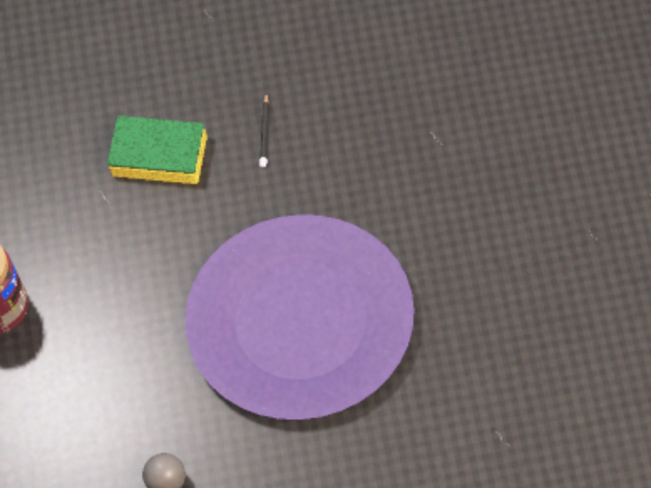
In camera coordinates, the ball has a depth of 2.06 m.
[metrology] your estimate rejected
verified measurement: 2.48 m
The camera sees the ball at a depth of 2.48 m.
